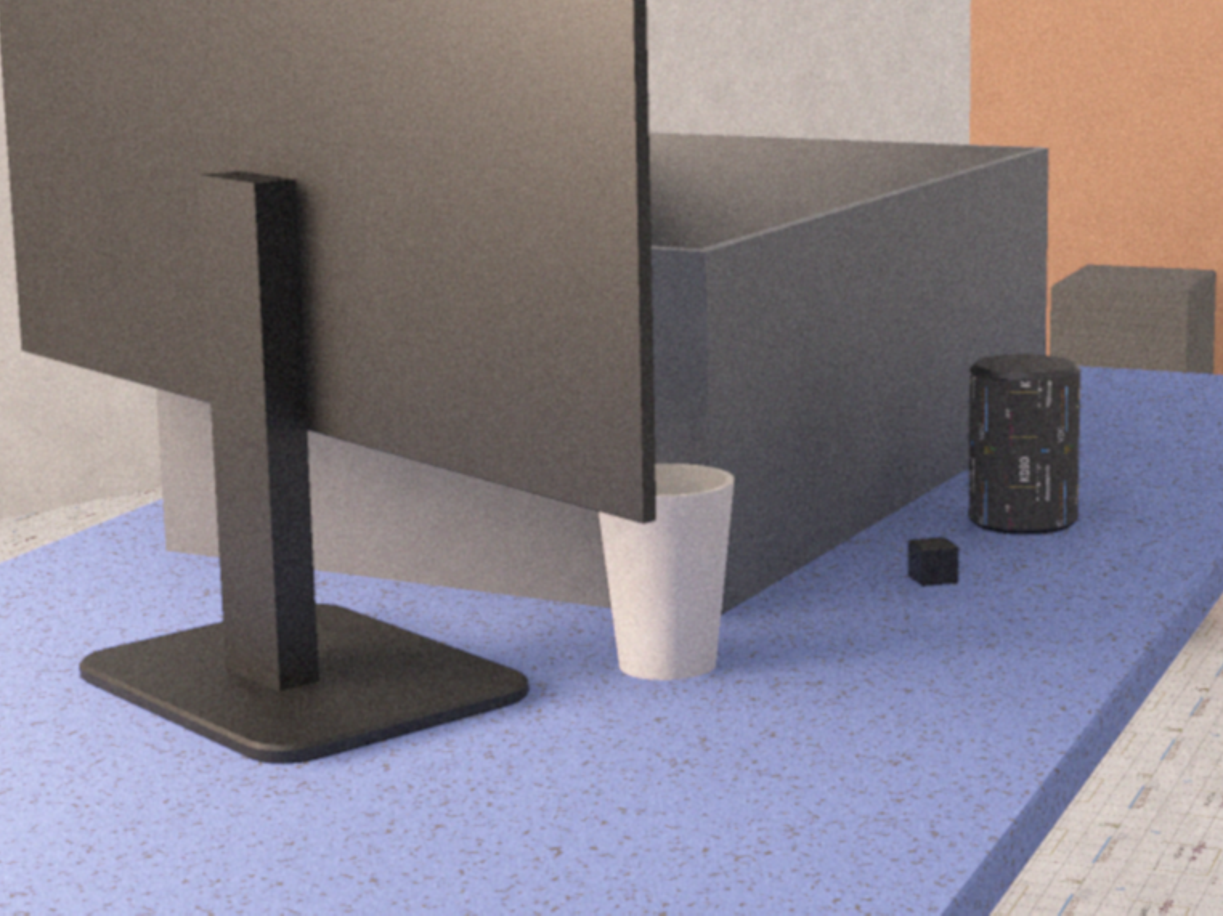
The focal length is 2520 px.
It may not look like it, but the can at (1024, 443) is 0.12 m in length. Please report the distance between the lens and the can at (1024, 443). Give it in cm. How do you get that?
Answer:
True size = 12.0 cm (your figure)
Opposite edges: (1023, 355), (1023, 535)
Size in the image = 535 - 355 = 180 px
Distance = focal length × true size / size in the image = 2520 × 12.0 / 180 = 168.0 cm
